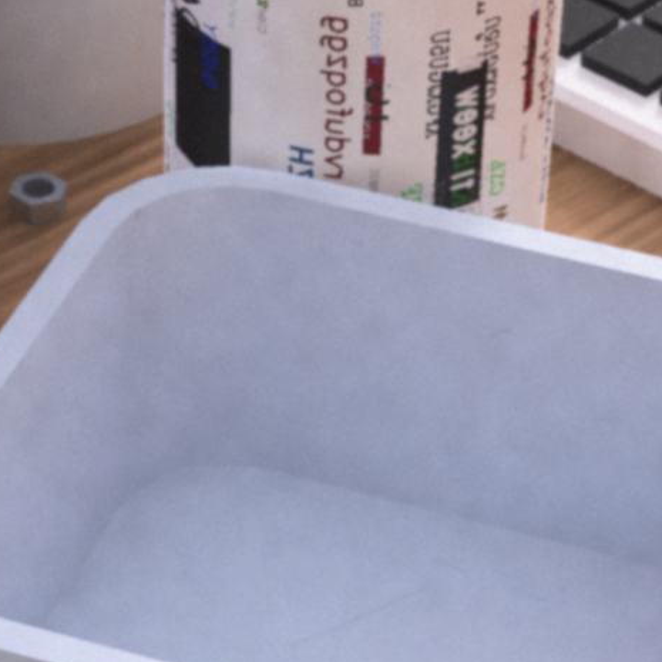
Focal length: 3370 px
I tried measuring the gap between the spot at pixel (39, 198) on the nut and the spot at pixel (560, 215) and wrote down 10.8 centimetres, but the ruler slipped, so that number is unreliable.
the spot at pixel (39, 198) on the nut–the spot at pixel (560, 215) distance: 9.7 centimetres
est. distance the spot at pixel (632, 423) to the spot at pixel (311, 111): 7.1 centimetres
